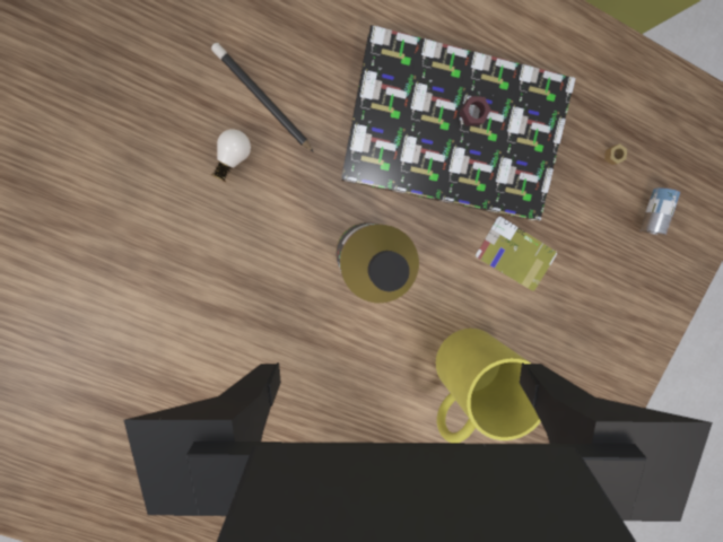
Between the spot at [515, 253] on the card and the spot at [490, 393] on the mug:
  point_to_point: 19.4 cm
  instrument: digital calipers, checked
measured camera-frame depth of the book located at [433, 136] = 49.4 cm
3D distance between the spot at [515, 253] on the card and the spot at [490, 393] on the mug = 19.4 cm
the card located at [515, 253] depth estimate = 55.1 cm
